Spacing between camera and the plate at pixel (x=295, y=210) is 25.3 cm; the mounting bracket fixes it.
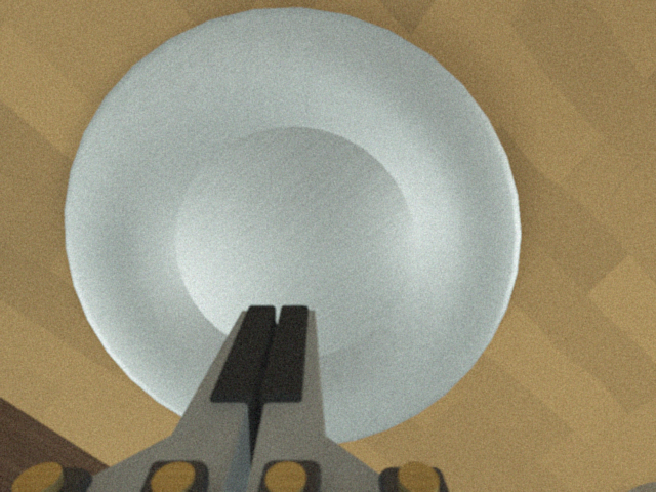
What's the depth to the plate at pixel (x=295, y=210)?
25.3 cm
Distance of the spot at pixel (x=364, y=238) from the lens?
25.8 cm
